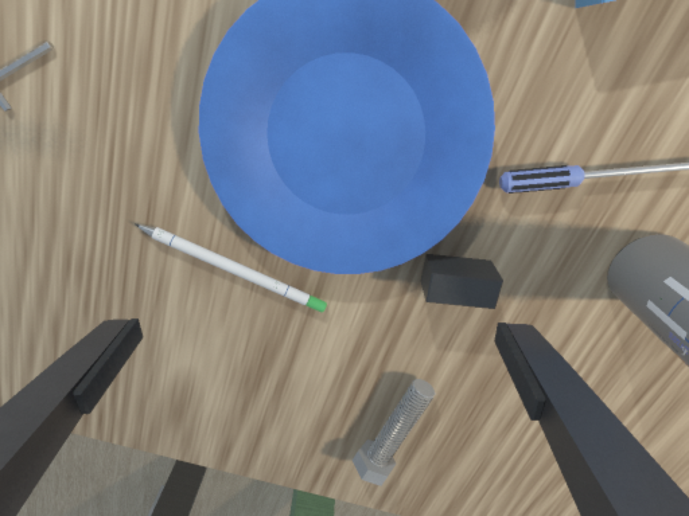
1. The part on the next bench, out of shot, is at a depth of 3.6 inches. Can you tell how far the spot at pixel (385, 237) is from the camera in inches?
Roughly 11.3 inches
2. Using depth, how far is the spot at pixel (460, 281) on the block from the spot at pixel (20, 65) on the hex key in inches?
Roughly 11.7 inches
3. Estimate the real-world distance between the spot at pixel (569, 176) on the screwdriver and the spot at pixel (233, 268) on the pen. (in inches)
Roughly 8.9 inches
